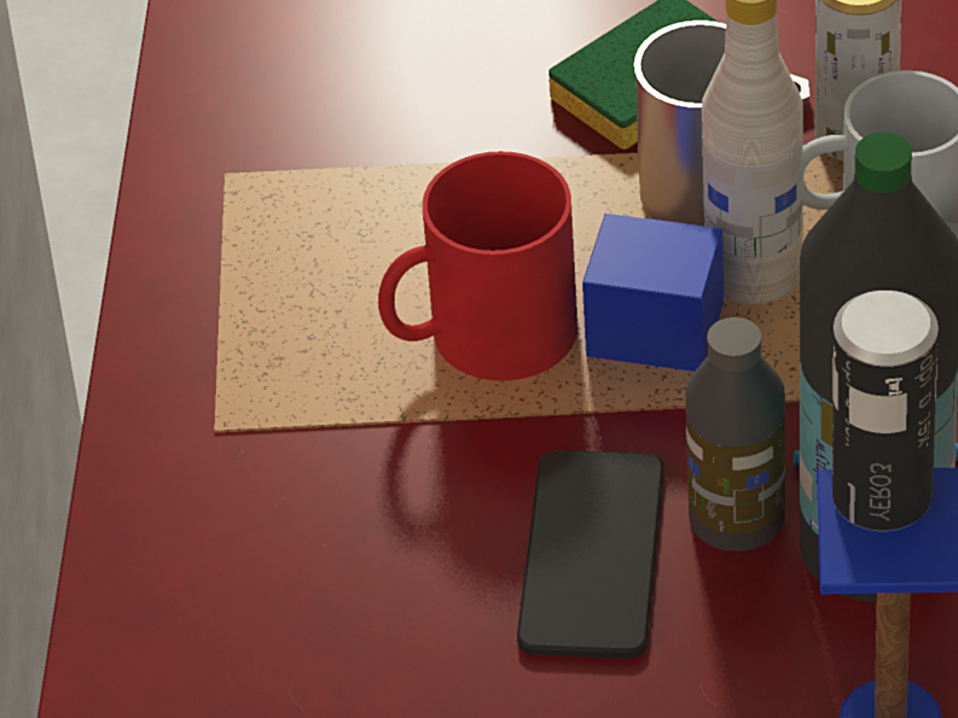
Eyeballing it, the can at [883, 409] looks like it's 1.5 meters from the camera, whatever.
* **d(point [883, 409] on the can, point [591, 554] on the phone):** 0.3 meters
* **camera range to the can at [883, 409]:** 2.1 meters
